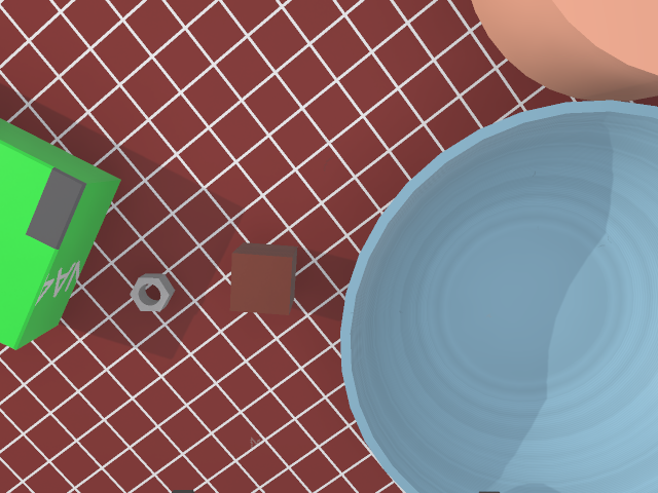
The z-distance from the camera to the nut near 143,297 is 187 mm.
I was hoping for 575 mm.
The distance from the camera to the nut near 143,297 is 187 mm.
